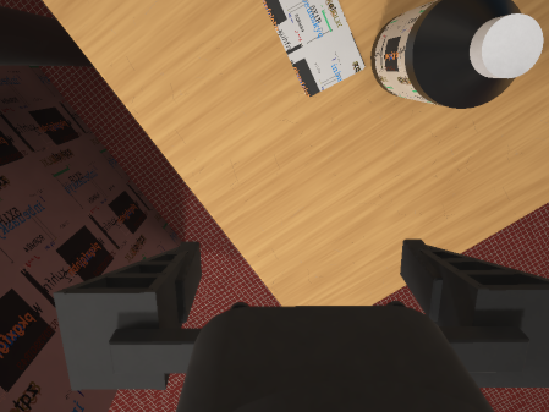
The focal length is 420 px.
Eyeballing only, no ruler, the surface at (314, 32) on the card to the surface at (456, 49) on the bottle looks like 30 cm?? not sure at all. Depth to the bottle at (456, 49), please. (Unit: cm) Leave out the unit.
23.4
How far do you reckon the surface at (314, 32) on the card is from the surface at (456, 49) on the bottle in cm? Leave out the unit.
14.4
